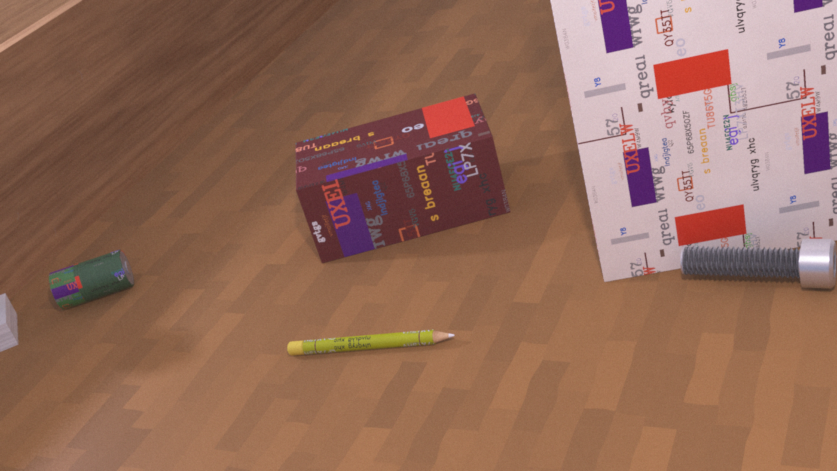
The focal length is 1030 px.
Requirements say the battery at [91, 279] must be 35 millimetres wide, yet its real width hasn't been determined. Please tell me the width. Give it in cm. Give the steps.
Depth ≈ 85.5 cm
Endpoints: (85, 261), (97, 297)
Span in pixels = √((97 - 85)² + (297 - 261)²) = 38 px
Actual span = depth · span in pixels / focal length = 85.5 · 38 / 1030 = 3.2 cm
